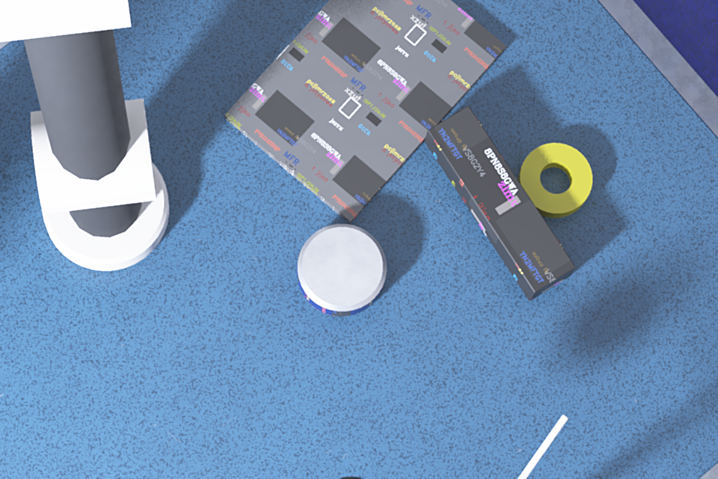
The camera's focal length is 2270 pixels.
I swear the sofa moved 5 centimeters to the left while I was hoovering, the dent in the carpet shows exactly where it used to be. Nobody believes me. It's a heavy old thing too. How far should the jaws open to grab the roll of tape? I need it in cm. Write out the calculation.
Depth ≈ 220.5 cm
Endpoints: (529, 197), (586, 159)
Span in pixels = √((586 - 529)² + (197 - 159)²) = 69 px
True span = depth × span in pixels / focal length = 220.5 × 69 / 2270 = 6.7 cm
